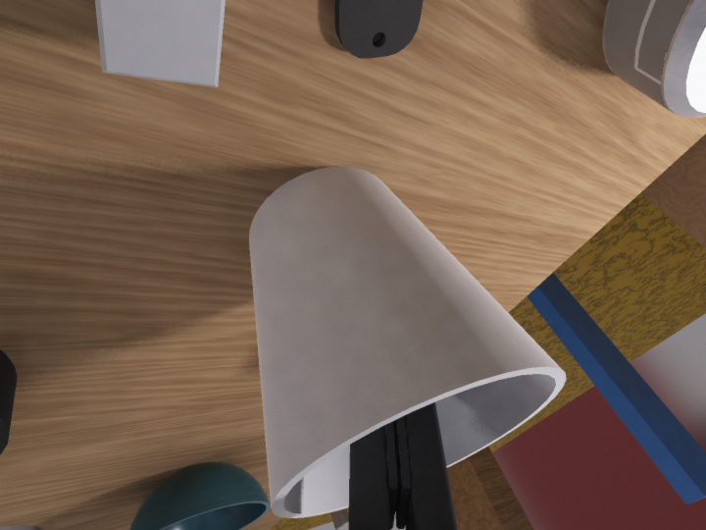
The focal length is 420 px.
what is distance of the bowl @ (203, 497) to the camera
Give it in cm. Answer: 27.3 cm
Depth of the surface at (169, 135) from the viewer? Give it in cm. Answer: 11.9 cm
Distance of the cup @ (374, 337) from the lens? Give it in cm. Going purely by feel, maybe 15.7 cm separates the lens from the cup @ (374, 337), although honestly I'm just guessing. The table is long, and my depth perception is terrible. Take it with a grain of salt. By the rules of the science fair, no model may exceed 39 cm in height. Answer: 9.5 cm
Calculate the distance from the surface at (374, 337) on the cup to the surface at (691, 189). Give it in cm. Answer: 119.5 cm
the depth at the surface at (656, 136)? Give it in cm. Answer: 20.6 cm
